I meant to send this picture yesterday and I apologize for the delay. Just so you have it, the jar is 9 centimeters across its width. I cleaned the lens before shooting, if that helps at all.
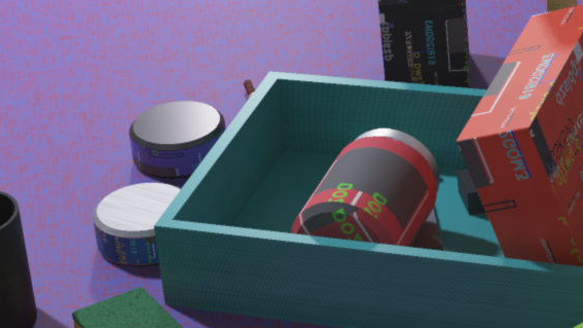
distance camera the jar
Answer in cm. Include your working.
Physical size ≈ 9.0 cm (given)
Edges: (328, 171), (422, 227)
Size in the image = sqrt((422 - 328)^2 + (227 - 171)^2) = 109 px
Focal length ≈ 2490 px
Distance = focal length * physical size / size in the image = 2490 * 9.0 / 109 = 205.6 cm
